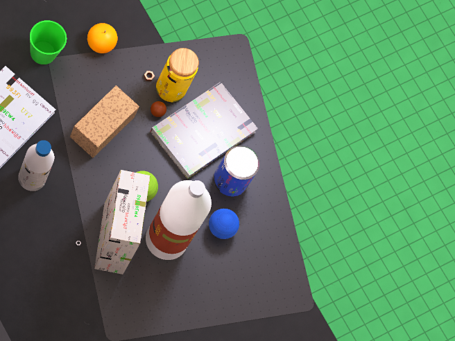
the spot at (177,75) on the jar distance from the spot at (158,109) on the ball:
0.4ft
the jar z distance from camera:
14.2ft
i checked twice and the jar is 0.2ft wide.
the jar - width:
0.2ft
